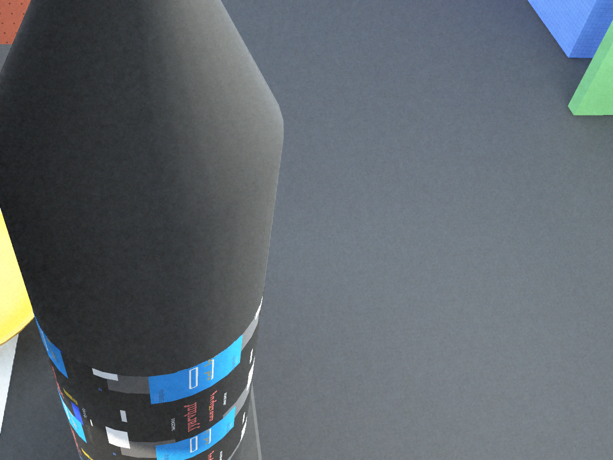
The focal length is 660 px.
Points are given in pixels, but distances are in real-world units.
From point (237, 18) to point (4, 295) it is 63.6 inches.
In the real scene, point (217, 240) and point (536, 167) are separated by 61.3 inches, point to point.
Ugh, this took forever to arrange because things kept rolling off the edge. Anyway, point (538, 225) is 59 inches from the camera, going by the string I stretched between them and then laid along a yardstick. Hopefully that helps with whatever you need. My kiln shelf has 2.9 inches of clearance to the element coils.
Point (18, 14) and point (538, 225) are 44.5 inches apart.
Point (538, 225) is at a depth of 59 inches.
